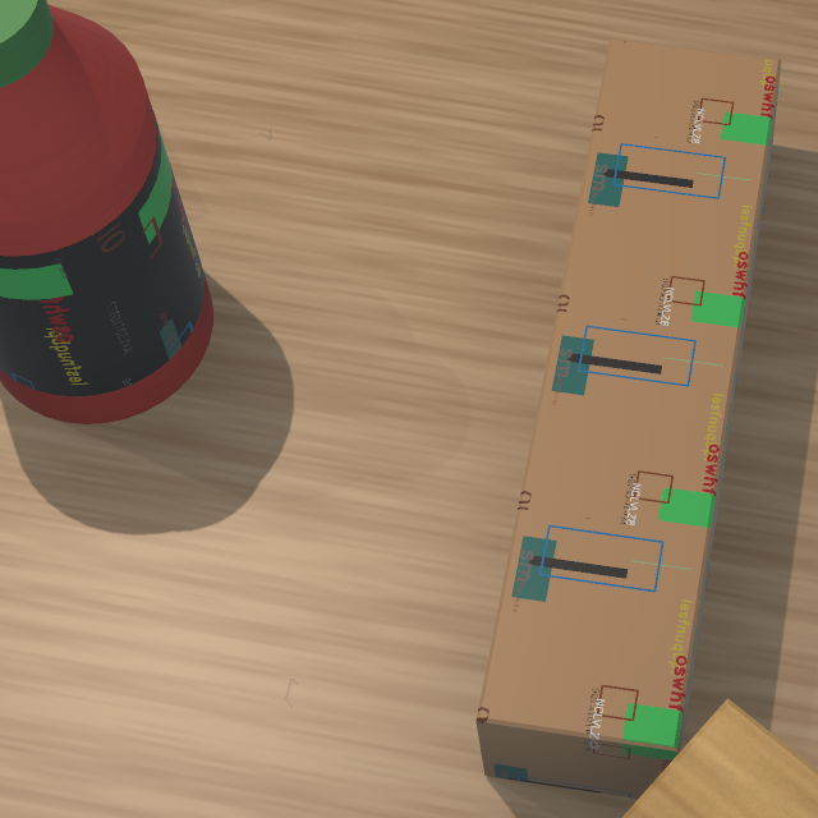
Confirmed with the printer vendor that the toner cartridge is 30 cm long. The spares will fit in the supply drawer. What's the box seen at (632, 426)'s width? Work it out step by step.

Depth ≈ 52.4 cm
Endpoints: (538, 403), (729, 432)
Apparent span = sqrt((729 - 538)^2 + (432 - 403)^2) = 193 px
Focal length ≈ 2240 px
Physical span = depth * apparent span / focal length = 52.4 * 193 / 2240 = 4.5 cm
